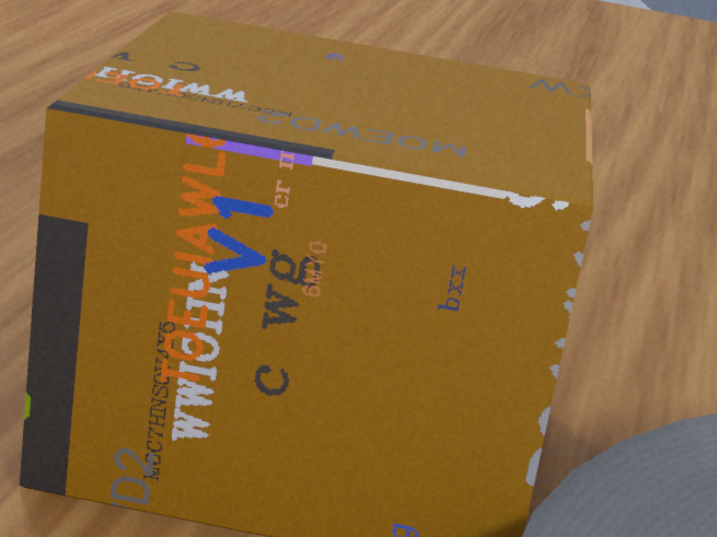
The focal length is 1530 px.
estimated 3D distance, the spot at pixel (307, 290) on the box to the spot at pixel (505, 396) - 44 mm
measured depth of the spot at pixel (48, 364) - 313 mm
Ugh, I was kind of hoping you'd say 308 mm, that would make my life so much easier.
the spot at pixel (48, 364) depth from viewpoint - 313 mm
